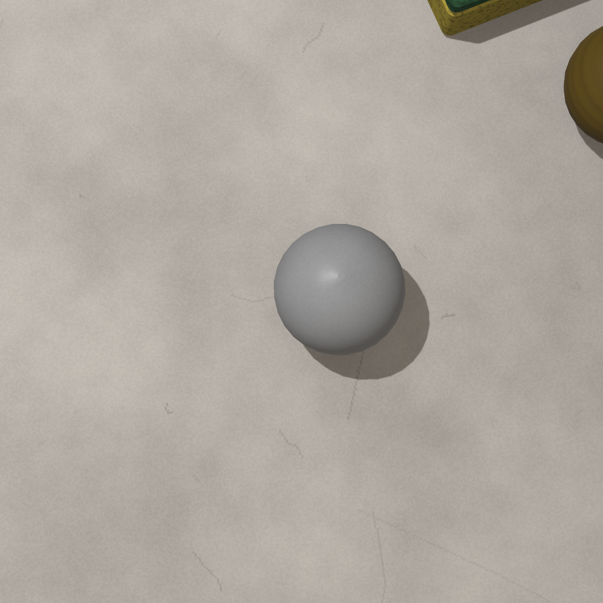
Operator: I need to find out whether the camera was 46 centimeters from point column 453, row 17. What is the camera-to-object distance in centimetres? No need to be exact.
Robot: Approximately 37 centimeters.
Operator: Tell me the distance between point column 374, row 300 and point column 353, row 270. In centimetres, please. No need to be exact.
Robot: About 1 centimeter.
